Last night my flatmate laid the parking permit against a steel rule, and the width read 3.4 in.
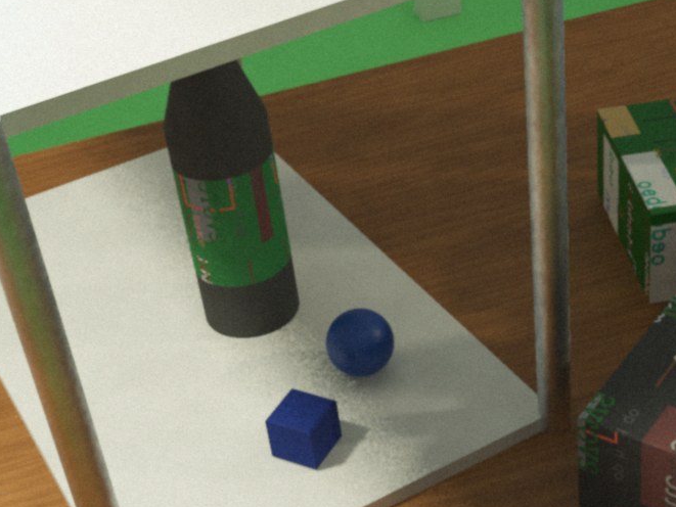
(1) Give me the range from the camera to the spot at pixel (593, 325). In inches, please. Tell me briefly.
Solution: The depth of the spot at pixel (593, 325) is 31.5 in.
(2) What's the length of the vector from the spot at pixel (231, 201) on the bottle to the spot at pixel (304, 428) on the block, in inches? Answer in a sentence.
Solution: The direct distance between the spot at pixel (231, 201) on the bottle and the spot at pixel (304, 428) on the block works out to 5.6 in.
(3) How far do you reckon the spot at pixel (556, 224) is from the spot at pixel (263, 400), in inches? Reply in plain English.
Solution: Straight-line distance, the spot at pixel (556, 224) to the spot at pixel (263, 400): 8.5 in.
